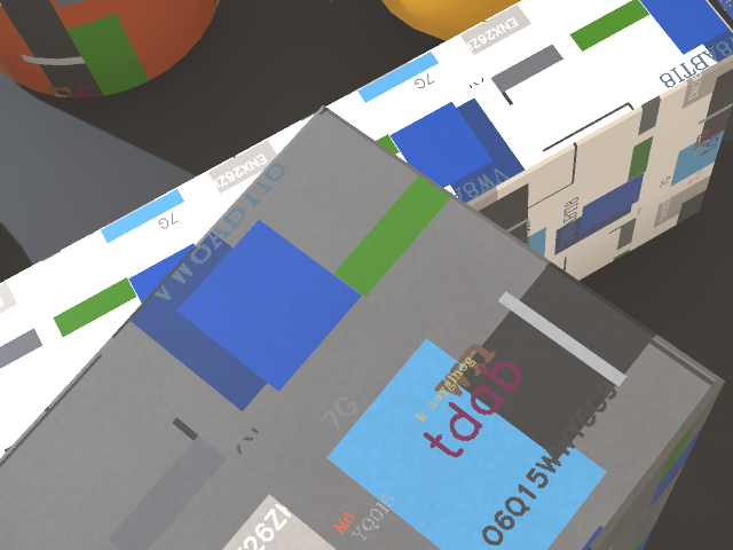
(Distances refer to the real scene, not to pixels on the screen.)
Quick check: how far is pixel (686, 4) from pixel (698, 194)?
2.9 inches.
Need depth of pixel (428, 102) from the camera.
11.5 inches.
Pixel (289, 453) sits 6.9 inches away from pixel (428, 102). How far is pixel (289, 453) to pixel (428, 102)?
6.9 inches.
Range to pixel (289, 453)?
6.3 inches.
